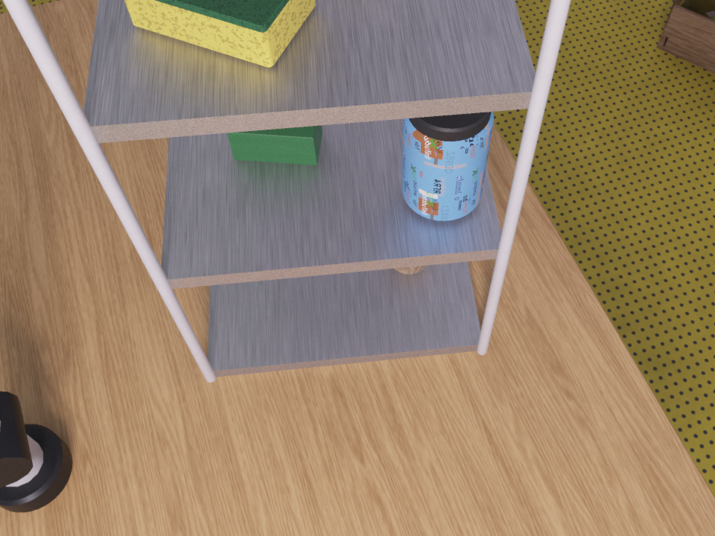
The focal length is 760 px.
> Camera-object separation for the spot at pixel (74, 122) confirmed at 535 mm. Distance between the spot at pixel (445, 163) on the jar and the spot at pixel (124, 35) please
279 mm
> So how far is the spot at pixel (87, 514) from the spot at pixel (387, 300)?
I get 413 mm.
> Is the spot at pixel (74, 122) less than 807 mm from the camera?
Yes.
